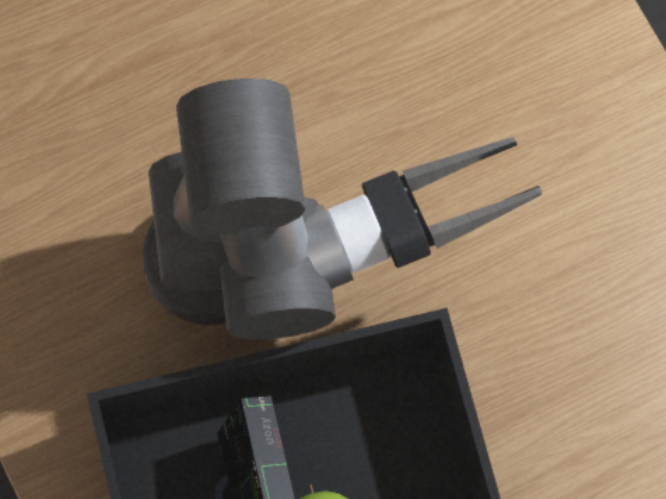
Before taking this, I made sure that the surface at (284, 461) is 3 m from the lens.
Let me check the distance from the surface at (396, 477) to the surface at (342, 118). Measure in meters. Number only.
0.52

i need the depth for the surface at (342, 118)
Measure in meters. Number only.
3.29

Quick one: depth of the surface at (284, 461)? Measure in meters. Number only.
3

